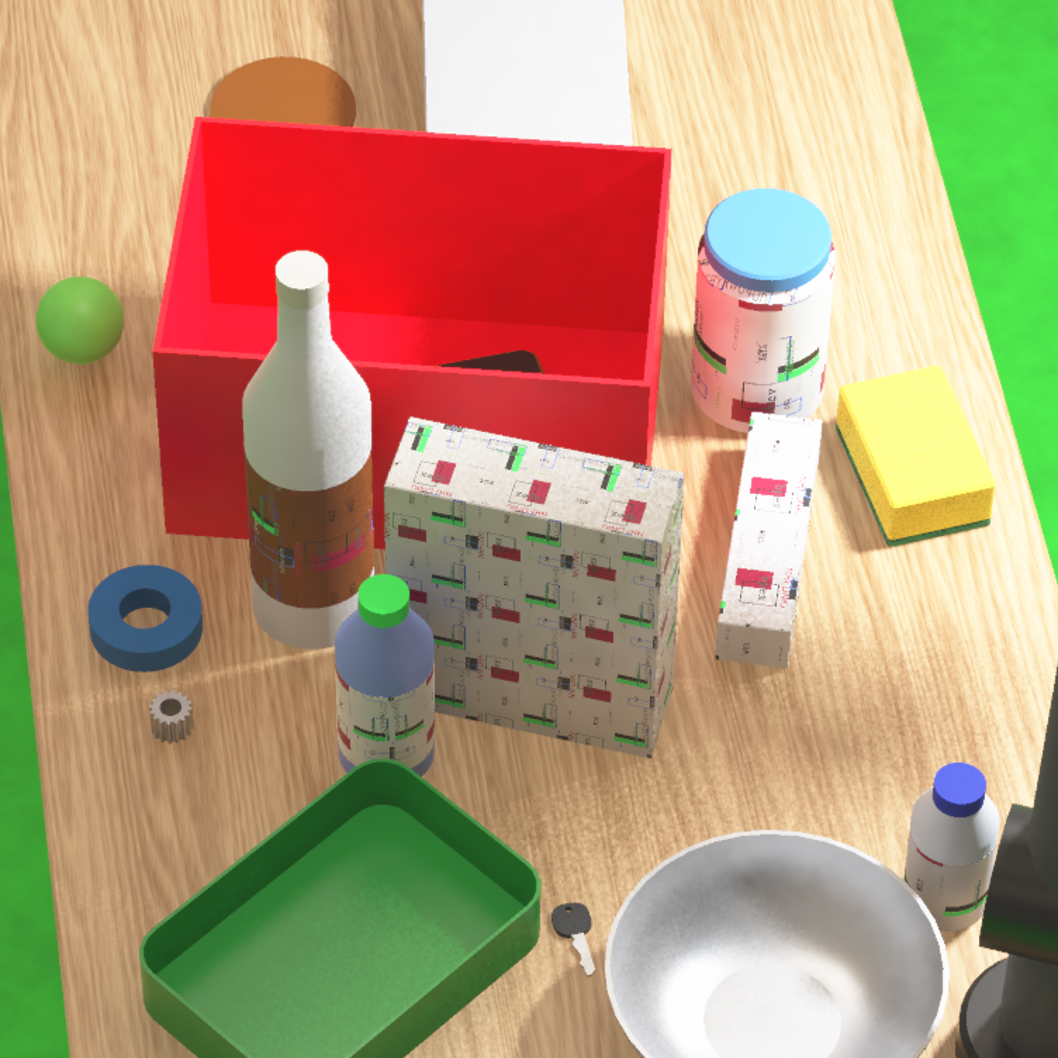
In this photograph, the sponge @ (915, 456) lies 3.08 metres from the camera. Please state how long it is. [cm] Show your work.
Depth ≈ 308.0 cm, as given
Opposite edges: (881, 378), (950, 533)
Apparent span = sqrt((950 - 881)^2 + (533 - 378)^2) = 170 px
Focal length ≈ 4890 px
Actual span = depth * apparent span / focal length = 308.0 * 170 / 4890 = 10.7 cm
